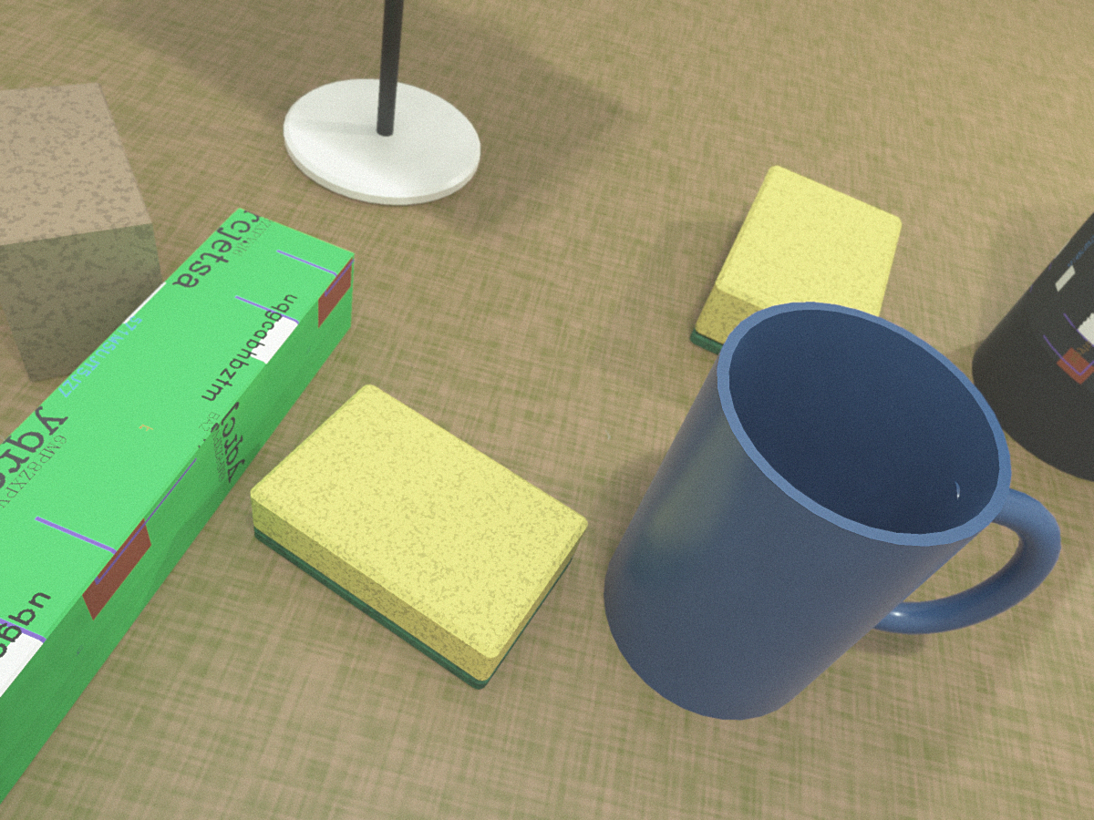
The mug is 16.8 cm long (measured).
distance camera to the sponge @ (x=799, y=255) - 49.8 cm
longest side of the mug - 16.8 cm
